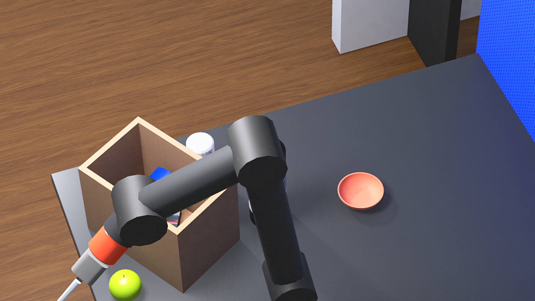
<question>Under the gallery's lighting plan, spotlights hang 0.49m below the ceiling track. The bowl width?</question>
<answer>approx. 0.11m</answer>
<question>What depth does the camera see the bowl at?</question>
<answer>approx. 3.79m</answer>
